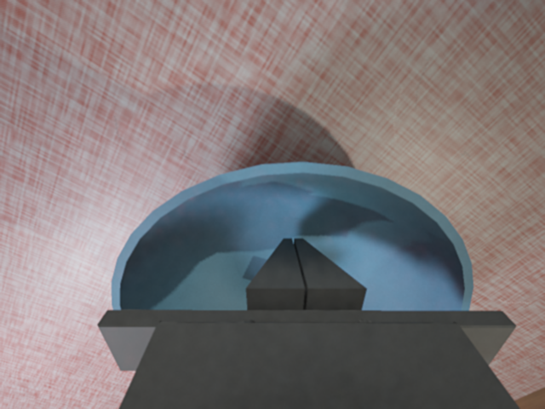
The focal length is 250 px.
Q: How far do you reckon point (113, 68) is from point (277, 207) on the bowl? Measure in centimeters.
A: Around 8.6cm.
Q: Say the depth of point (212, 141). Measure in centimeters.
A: It's roughly 10.8cm from the lens.
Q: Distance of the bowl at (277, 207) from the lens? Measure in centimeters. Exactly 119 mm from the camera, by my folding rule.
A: 11.9cm.
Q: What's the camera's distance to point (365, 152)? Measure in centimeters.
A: Depth: 11.1cm.
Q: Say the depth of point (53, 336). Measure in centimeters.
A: Depth: 17.2cm.
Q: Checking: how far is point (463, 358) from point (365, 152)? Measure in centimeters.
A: 7.9cm
